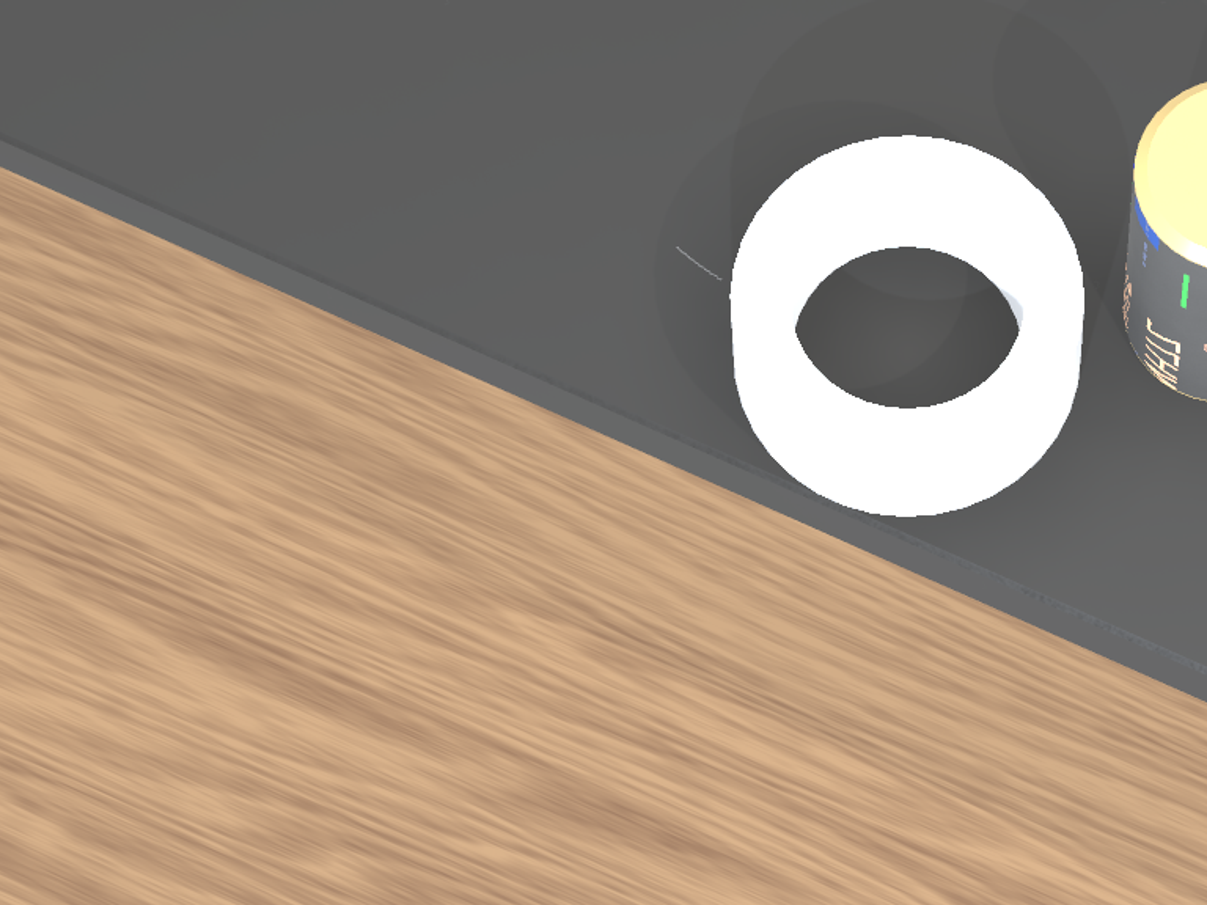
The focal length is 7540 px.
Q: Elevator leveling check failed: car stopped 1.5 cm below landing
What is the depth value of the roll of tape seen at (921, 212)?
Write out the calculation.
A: Actual span ≈ 11.2 cm
Opposite edges: (733, 326), (1082, 326)
Span in pixels = 1082 − 733 = 349 px
Distance from the camera = focal length × actual span / span in pixels = 7540 × 11.2 / 349 = 242.0 cm
